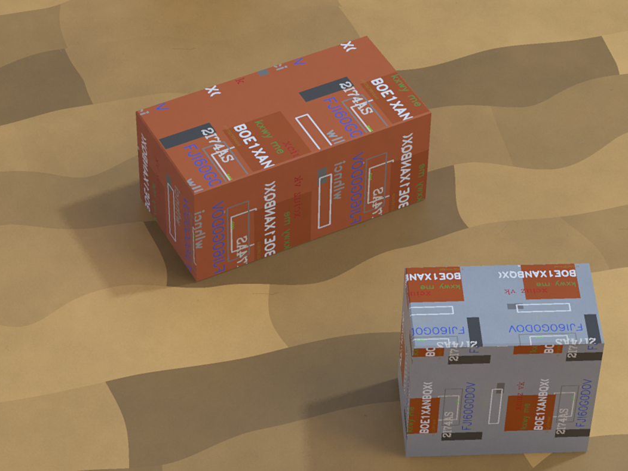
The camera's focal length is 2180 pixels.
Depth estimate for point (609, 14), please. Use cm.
130.3
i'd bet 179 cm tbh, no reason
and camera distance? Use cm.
130.3
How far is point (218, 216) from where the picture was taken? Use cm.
111.5
